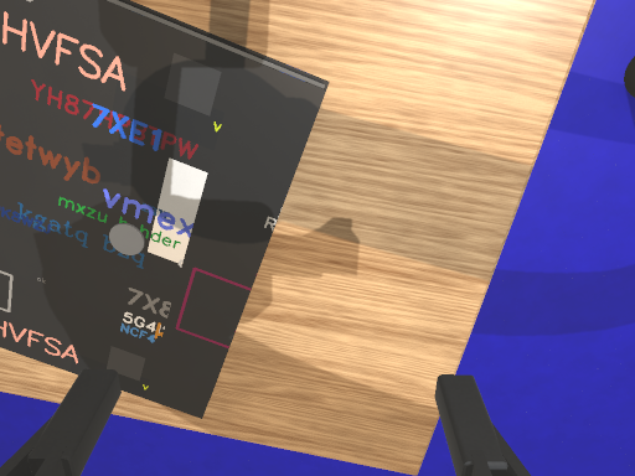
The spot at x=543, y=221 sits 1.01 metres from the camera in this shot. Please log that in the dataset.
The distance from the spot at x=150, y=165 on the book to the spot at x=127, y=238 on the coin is 0.05 metres.
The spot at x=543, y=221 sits 1.01 metres from the camera.
